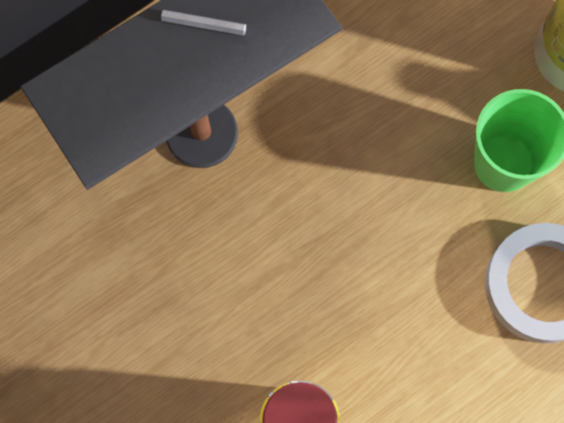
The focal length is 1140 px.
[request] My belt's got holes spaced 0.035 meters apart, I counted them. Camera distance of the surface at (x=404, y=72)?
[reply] 1.115 meters
